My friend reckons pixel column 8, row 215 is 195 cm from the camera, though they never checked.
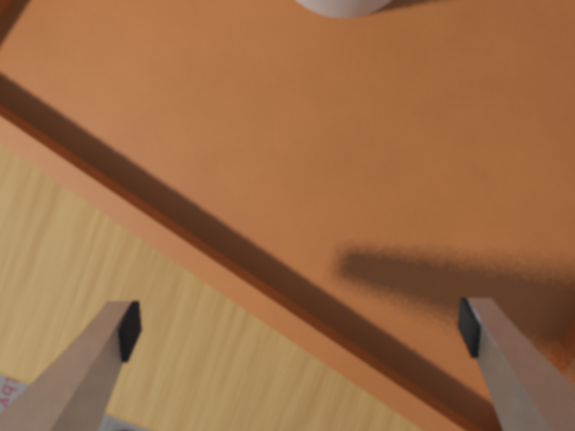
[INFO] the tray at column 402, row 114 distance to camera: 22 cm
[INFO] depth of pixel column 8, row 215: 24 cm
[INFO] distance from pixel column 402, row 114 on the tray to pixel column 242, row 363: 11 cm
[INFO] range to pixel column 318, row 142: 23 cm
